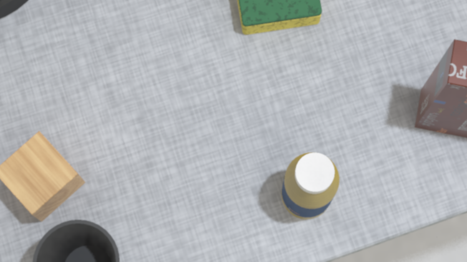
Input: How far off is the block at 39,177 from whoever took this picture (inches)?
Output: 37.4 inches
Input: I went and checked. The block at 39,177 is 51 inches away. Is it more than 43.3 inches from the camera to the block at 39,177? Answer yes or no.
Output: yes
